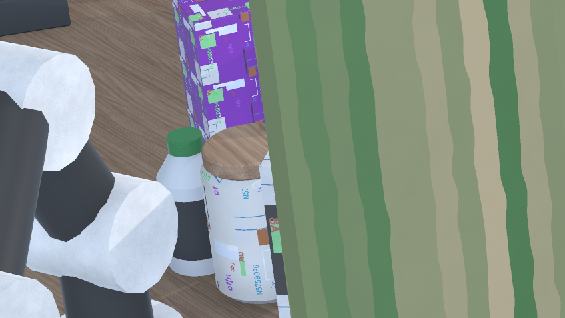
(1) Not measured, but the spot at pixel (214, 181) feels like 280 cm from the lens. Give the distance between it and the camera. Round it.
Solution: 261 cm
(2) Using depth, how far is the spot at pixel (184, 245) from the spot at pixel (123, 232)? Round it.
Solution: 22 cm
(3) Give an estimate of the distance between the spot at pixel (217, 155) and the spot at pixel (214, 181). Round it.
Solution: 2 cm
